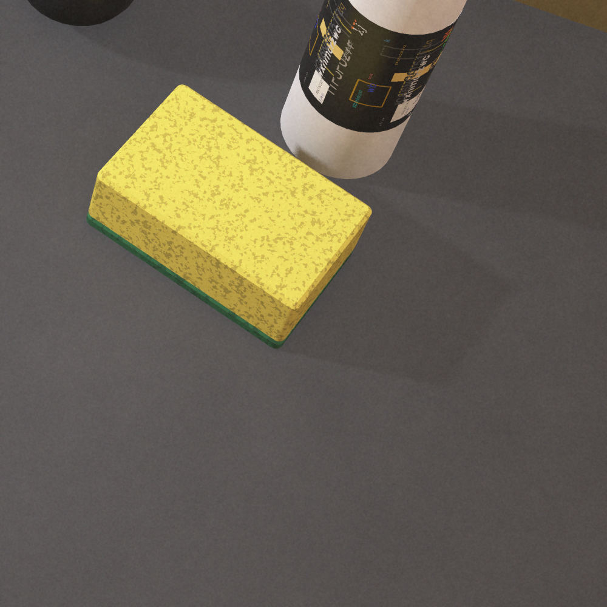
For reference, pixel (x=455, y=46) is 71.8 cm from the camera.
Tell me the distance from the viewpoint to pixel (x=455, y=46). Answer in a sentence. The camera is 71.8 cm from pixel (x=455, y=46).
